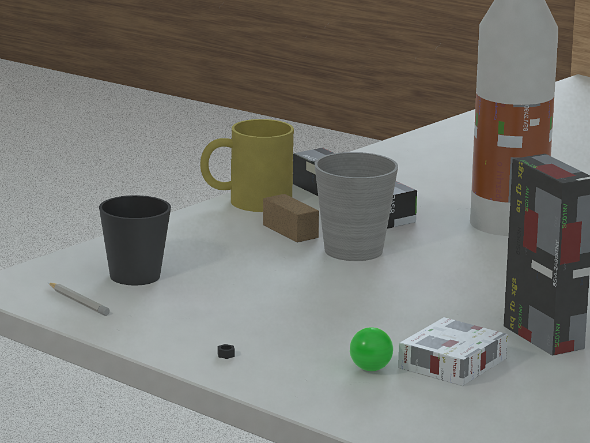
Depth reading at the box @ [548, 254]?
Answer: ~2.43 meters
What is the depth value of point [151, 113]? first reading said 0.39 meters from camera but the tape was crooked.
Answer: ~6.15 meters
